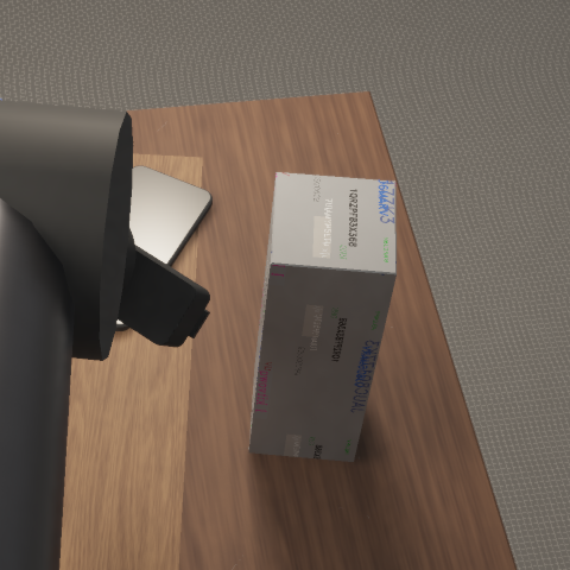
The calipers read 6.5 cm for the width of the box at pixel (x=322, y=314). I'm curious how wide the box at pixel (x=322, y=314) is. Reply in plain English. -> 6.5 cm, going by the figure you gave.
